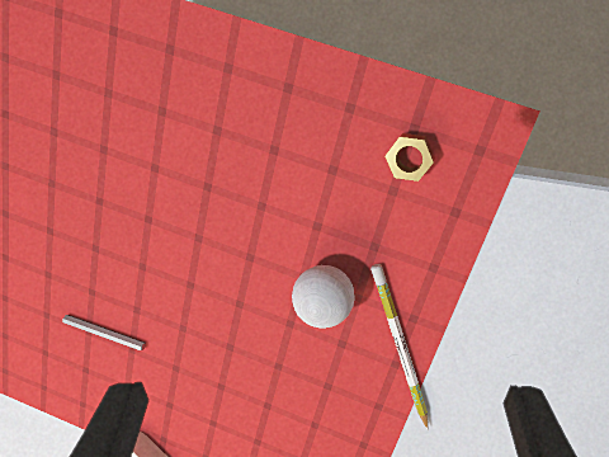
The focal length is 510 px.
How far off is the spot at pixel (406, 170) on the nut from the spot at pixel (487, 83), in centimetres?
71.6 cm
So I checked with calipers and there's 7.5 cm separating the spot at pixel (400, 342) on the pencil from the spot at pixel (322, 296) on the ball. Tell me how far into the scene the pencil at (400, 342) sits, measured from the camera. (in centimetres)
36.3 cm
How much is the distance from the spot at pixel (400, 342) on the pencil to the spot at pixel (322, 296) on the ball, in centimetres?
7.5 cm
